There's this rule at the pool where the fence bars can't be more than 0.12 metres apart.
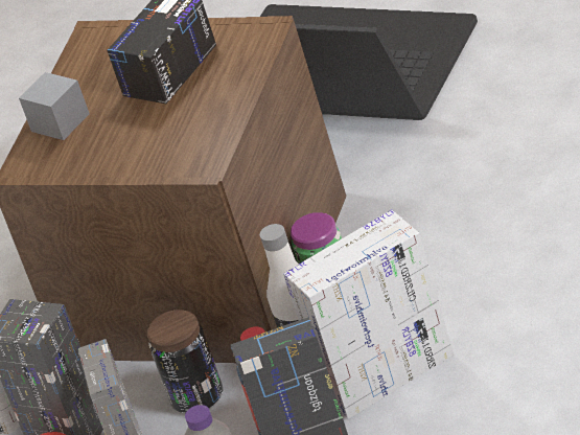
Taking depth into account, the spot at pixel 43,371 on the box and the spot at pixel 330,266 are 0.37 metres apart.
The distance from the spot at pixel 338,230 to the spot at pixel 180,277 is 0.22 metres.
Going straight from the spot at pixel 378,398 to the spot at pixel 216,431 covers 0.23 metres.
